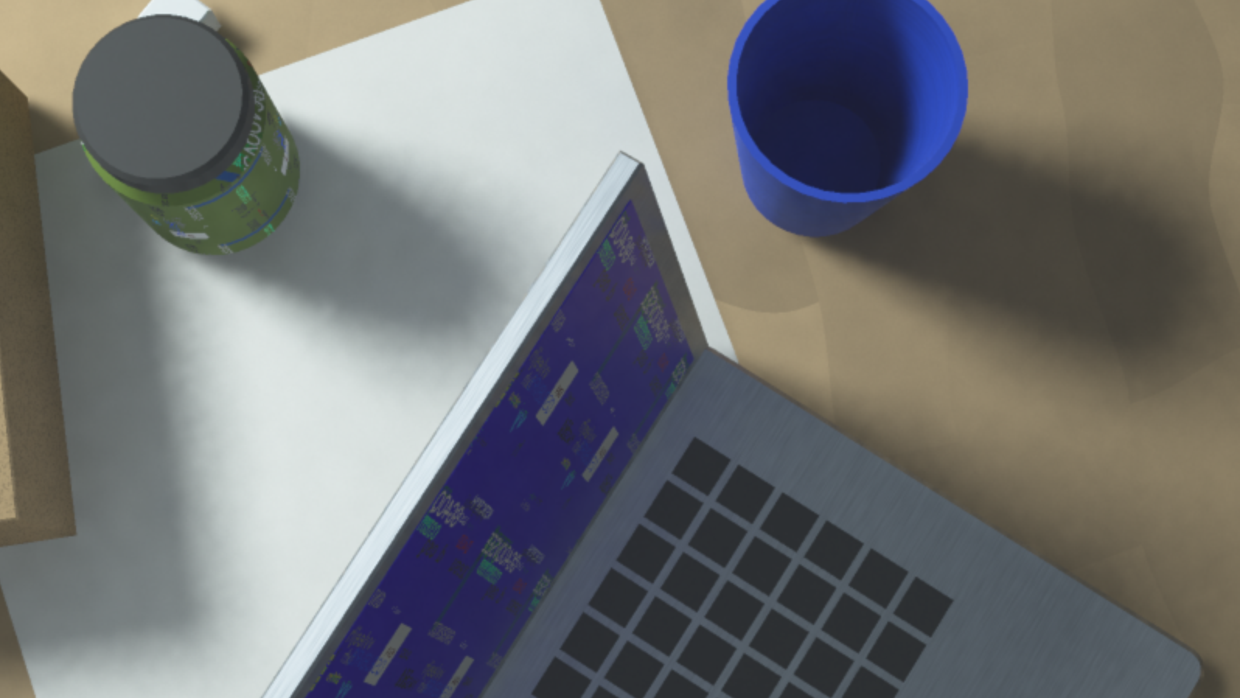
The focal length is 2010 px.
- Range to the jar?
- 0.663 meters from the camera.
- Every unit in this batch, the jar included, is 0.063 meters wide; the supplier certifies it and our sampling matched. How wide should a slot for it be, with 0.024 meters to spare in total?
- That comes to 0.087 meters.
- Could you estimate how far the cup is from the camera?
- That's 0.768 meters.
